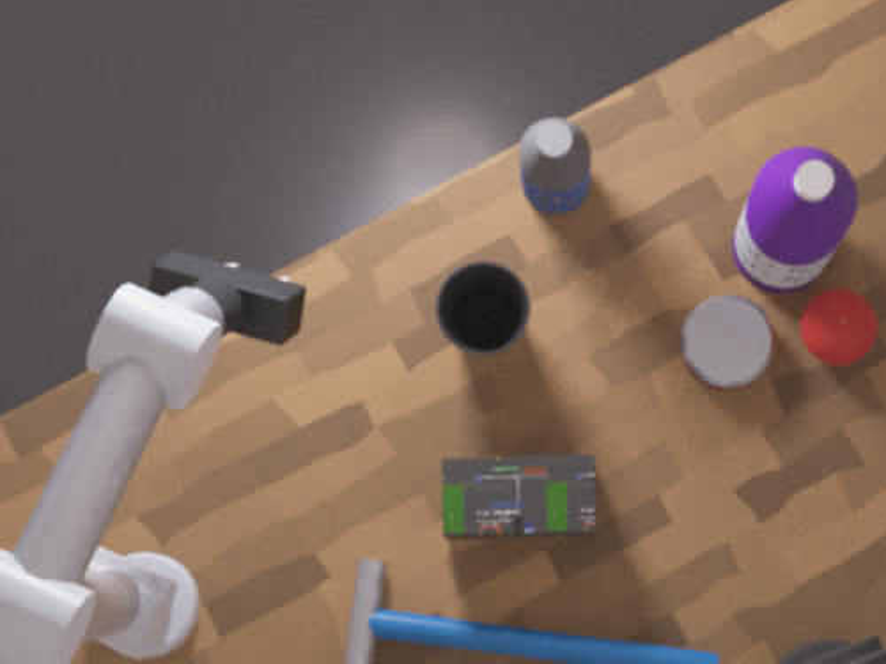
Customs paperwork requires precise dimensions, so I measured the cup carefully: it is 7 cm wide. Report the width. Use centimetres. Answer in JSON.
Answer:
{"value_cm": 7}
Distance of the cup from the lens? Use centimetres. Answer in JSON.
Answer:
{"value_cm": 176}
